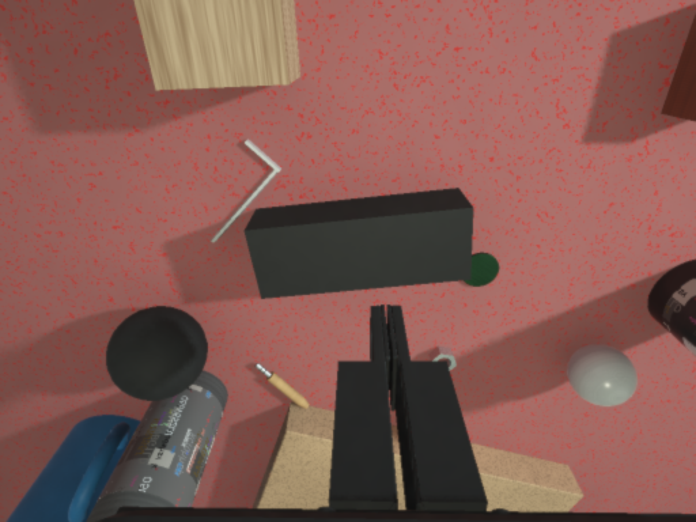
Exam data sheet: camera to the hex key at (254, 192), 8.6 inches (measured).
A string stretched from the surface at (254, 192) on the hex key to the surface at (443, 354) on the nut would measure 6.2 inches.
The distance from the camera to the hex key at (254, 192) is 8.6 inches.
